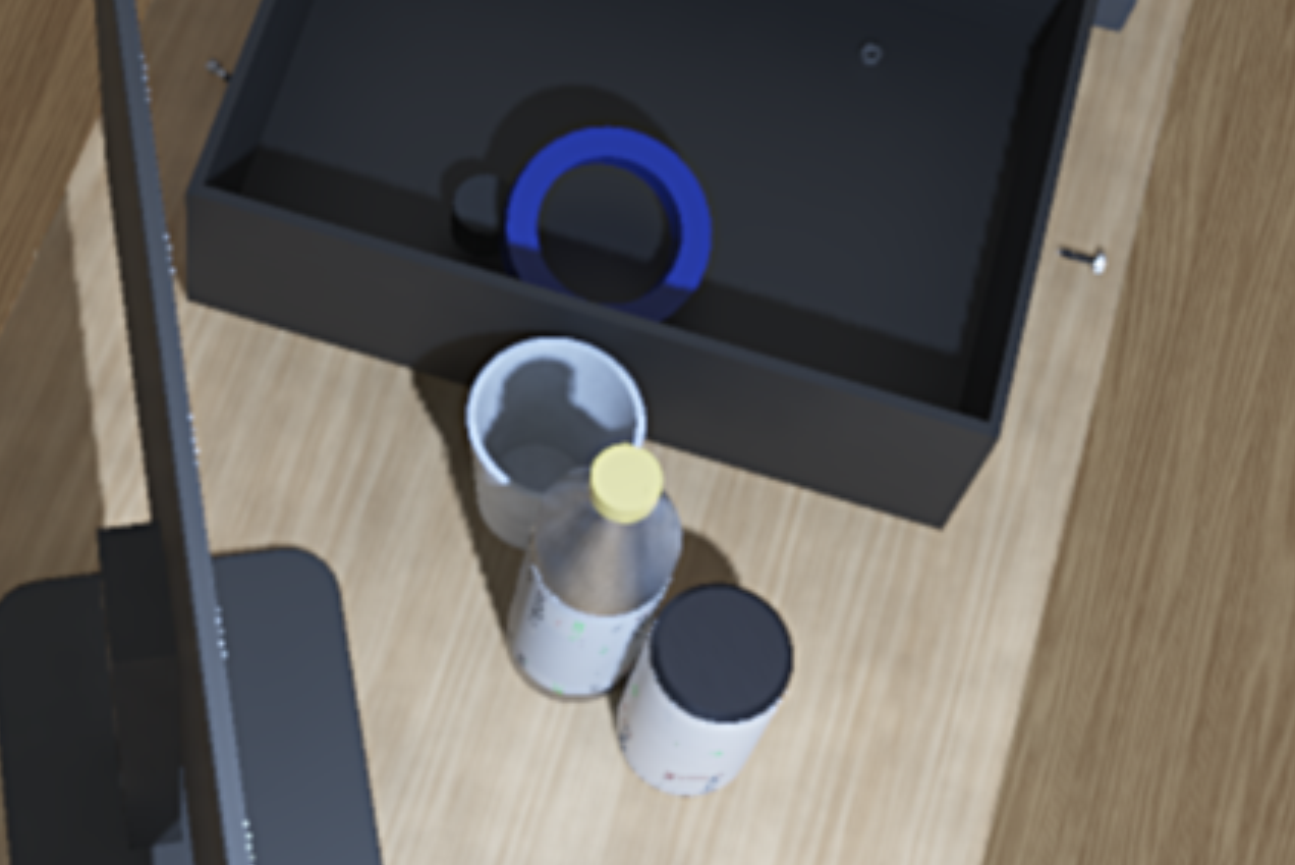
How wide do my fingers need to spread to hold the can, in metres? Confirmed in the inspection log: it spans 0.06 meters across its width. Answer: 0.06
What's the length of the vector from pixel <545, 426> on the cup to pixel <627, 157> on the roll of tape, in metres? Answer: 0.14
